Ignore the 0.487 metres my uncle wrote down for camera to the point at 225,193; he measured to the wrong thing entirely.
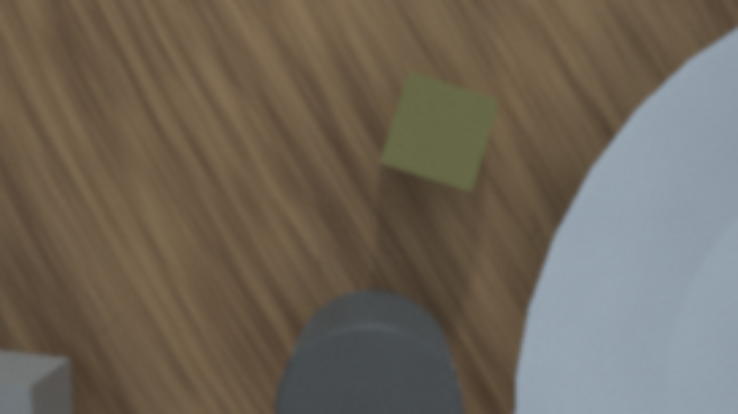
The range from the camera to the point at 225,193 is 0.231 metres.
